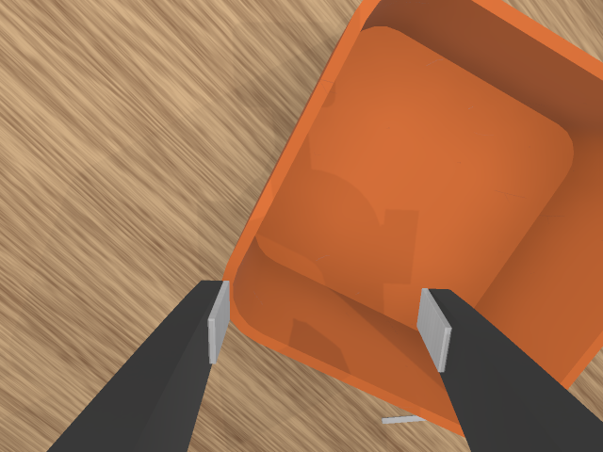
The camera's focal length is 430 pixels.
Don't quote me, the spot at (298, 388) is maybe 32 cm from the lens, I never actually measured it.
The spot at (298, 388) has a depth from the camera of 24.5 cm.
